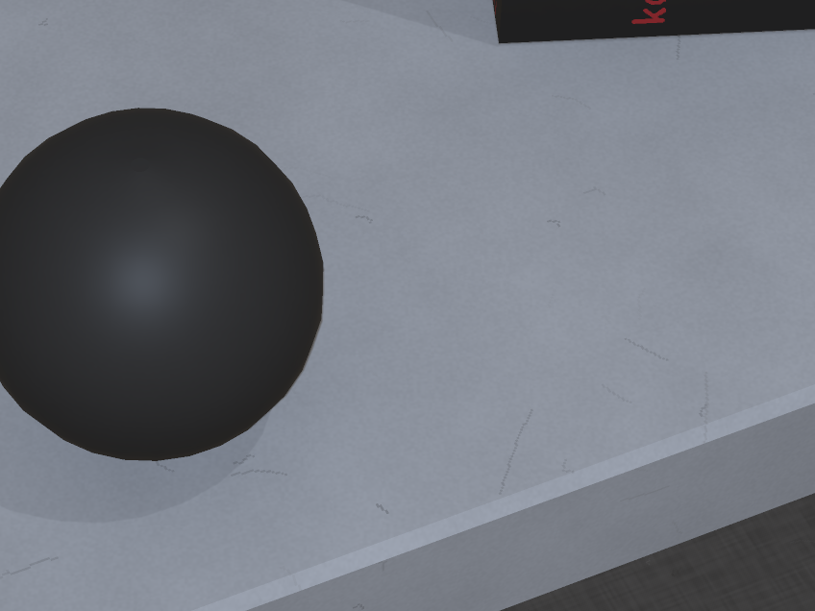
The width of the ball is 5.2 centimetres.
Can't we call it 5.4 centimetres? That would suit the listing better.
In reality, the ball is 5.2 centimetres wide.
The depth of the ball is 41.8 centimetres.
